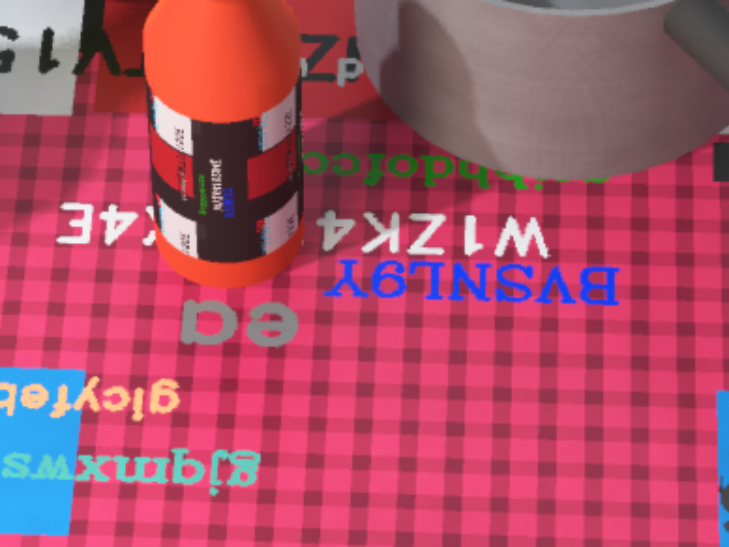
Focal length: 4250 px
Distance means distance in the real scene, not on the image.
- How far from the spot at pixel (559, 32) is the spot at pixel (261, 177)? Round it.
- 12 centimetres
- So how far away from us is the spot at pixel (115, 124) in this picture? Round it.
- 166 centimetres
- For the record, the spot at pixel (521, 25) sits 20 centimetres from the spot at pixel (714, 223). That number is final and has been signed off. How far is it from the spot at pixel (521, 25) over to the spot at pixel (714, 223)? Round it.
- 20 centimetres
